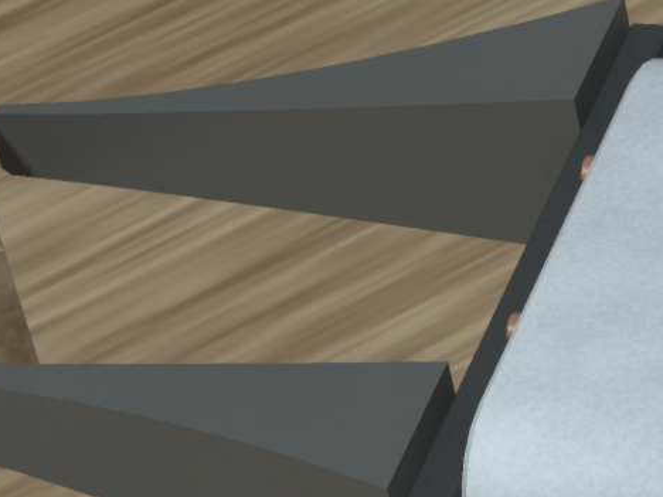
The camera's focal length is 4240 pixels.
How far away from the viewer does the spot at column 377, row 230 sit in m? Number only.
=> 0.887
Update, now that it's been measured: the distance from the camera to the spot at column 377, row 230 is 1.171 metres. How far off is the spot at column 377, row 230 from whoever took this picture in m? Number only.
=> 1.171
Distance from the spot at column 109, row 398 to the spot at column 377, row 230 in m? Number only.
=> 0.426
